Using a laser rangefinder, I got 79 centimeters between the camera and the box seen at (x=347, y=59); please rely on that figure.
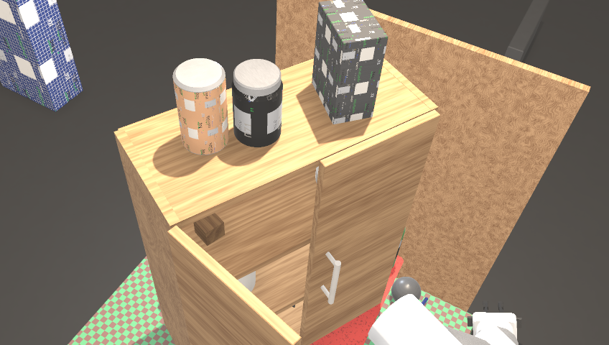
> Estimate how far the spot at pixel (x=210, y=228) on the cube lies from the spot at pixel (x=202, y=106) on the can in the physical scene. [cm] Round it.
roughly 26 centimeters
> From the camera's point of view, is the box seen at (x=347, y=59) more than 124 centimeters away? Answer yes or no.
no
